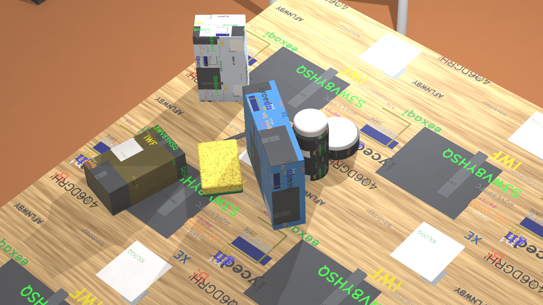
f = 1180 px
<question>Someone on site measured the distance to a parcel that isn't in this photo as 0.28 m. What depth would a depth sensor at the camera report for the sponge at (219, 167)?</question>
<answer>~2.1 m</answer>
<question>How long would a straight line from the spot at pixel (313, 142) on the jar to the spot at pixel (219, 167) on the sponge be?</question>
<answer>~0.19 m</answer>
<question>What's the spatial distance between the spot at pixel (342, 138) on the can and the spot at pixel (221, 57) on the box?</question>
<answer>~0.27 m</answer>
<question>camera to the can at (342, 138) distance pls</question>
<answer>~2.13 m</answer>
